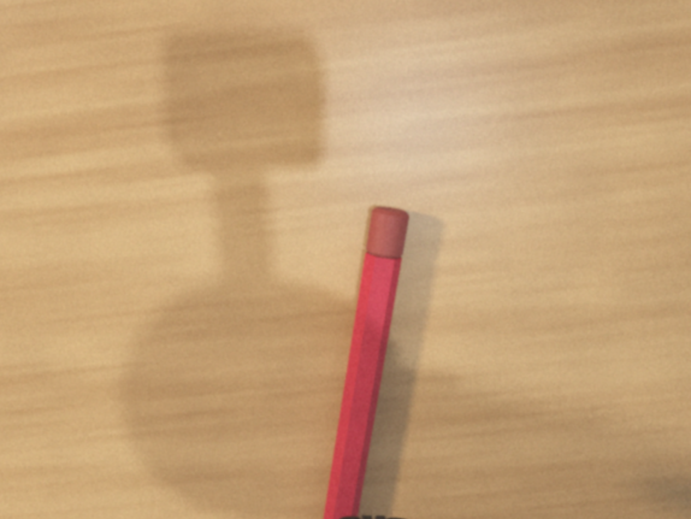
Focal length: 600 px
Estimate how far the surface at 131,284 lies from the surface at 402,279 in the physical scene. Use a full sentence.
The surface at 402,279 and the surface at 131,284 are 0.078 metres apart.

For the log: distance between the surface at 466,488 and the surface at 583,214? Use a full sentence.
Taking depth into account, the surface at 466,488 and the surface at 583,214 are 0.09 metres apart.

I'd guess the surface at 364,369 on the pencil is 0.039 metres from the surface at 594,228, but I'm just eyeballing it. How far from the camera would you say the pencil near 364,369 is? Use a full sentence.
The camera is separated from the pencil near 364,369 by 0.169 metres.

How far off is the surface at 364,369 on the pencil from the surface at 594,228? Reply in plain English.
Straight-line distance, the surface at 364,369 on the pencil to the surface at 594,228: 0.076 metres.

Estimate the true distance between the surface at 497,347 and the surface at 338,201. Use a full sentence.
A string stretched from the surface at 497,347 to the surface at 338,201 would measure 0.063 metres.

